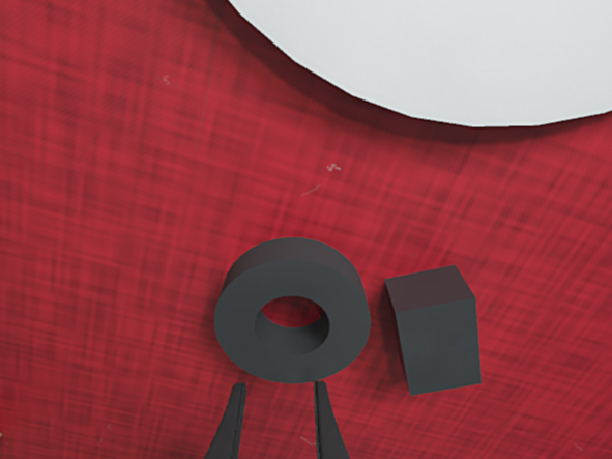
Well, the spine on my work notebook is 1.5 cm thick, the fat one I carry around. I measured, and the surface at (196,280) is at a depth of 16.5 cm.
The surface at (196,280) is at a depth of 16.5 cm.
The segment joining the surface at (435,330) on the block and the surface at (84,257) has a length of 13.5 cm.
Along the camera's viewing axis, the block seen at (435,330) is 14.9 cm out.
